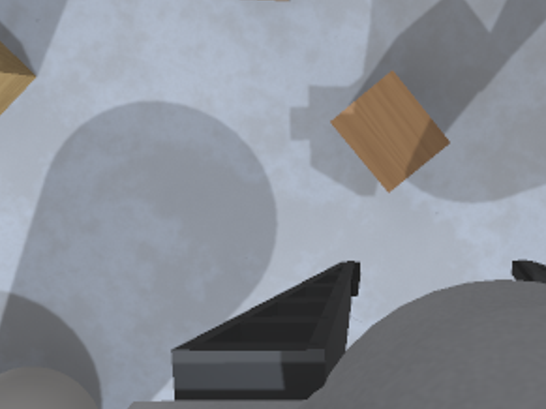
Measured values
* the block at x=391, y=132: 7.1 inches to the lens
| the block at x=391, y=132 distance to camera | 7.1 inches |
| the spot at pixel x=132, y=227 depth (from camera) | 9.6 inches |
